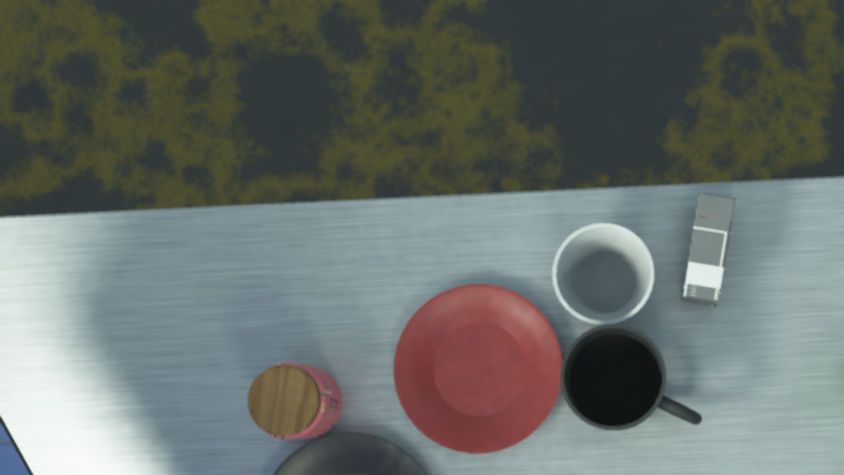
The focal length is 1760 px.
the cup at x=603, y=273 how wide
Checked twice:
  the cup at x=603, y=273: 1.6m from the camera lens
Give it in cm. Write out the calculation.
Depth ≈ 160.0 cm, as given
Opposite edges: (552, 274), (653, 274)
Apparent span = 653 − 552 = 101 px
Physical span = depth × apparent span ÷ focal length = 160.0 × 101 ÷ 1760 = 9.2 cm
